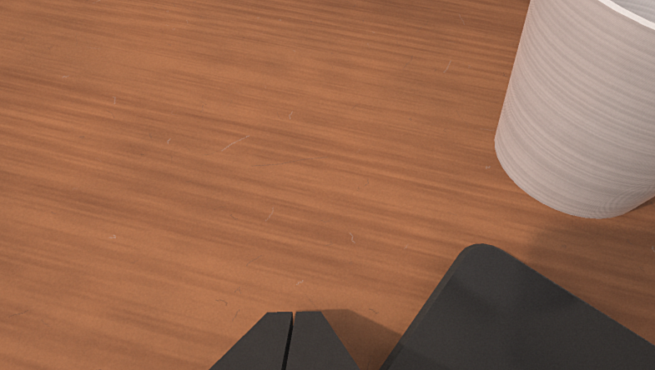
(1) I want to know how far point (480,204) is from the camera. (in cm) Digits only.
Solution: 16
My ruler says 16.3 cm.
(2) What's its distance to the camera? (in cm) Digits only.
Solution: 16.3
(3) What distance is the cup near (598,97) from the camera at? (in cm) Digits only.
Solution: 11.9
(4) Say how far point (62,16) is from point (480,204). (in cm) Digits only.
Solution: 22.3
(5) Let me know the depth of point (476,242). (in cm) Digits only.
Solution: 15.3
